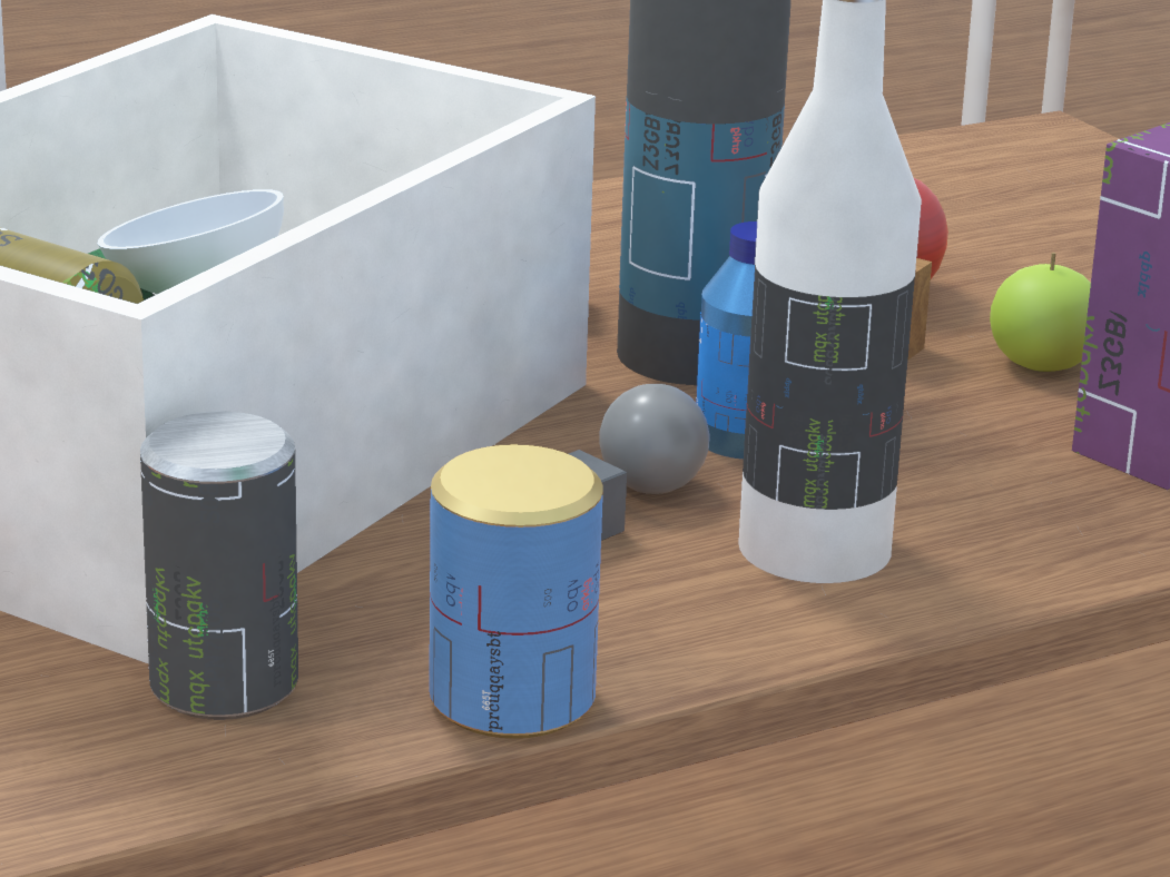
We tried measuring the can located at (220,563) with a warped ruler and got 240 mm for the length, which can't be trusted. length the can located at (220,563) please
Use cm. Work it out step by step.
Distance ~ 117.7 cm
Edge pixels: (217, 412), (221, 719)
Span in the image = sqrt((221 - 217)**2 + (719 - 412)**2) = 307 px
Focal length ~ 2710 px
Physical span = distance * span in the image / focal length = 117.7 * 307 / 2710 = 13.3 cm
